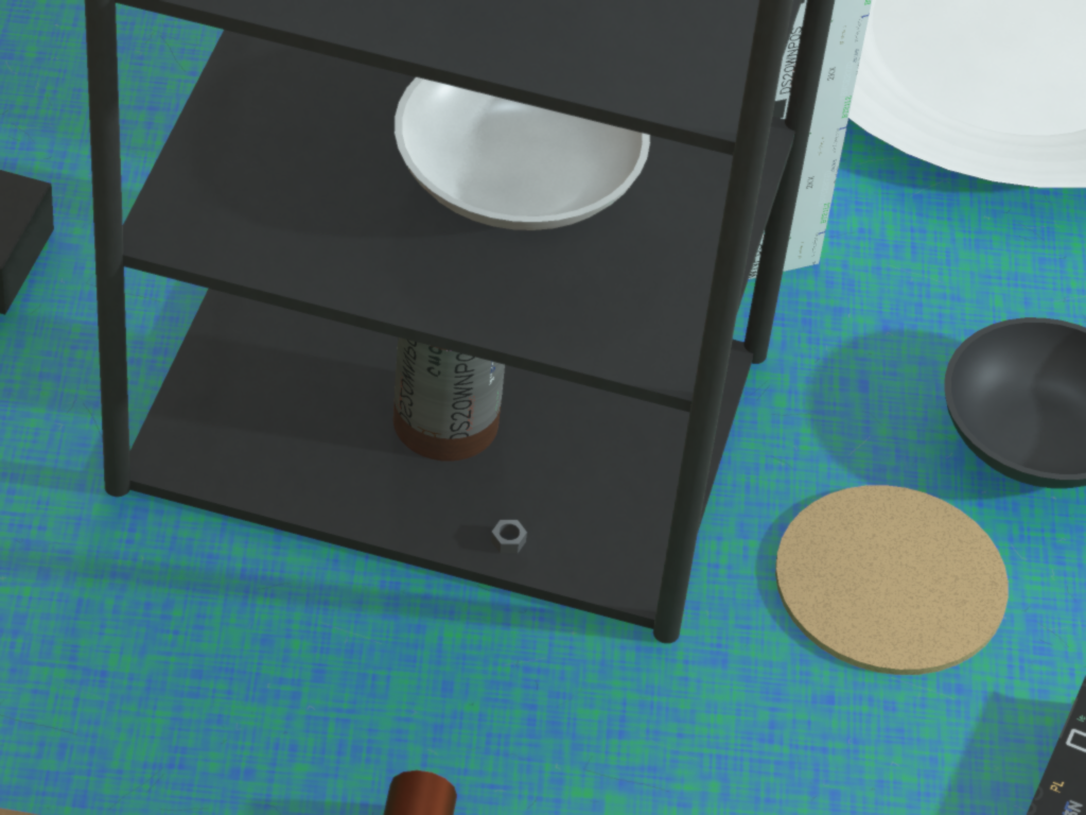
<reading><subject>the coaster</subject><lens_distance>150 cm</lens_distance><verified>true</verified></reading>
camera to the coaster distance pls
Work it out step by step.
Depth = 150.0 cm, as given
Answer: 150.0 cm
